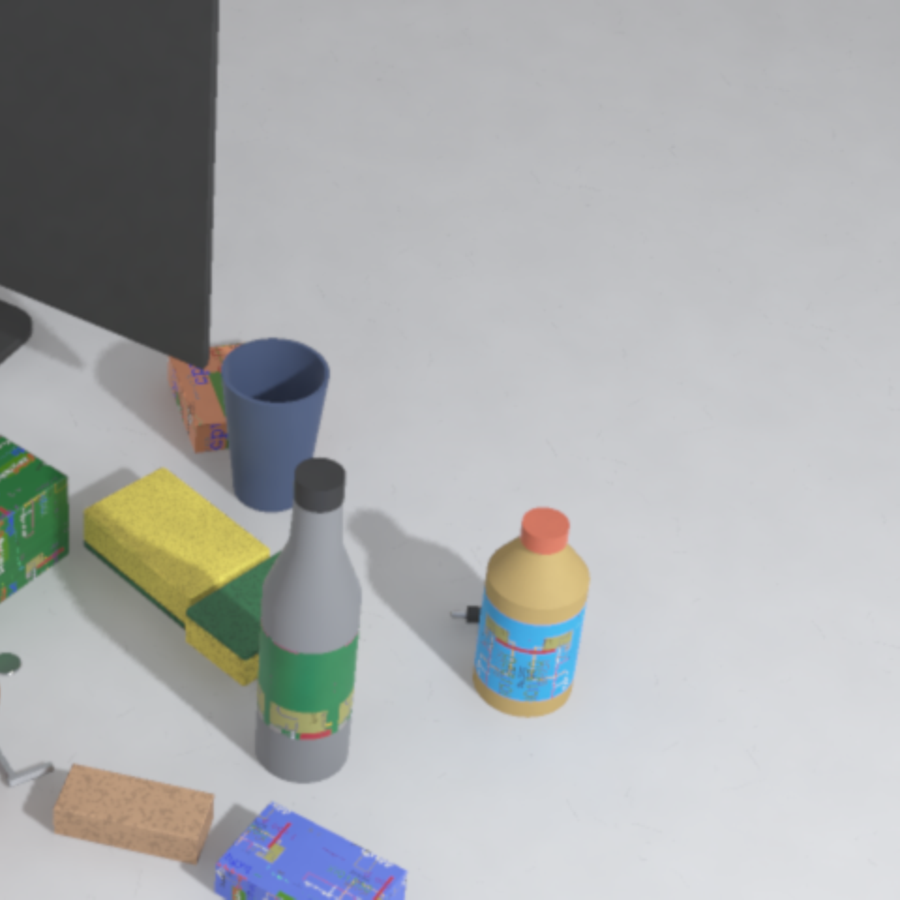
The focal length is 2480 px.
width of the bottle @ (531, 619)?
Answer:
0.06 metres.
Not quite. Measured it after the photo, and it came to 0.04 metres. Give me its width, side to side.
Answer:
0.04 metres.
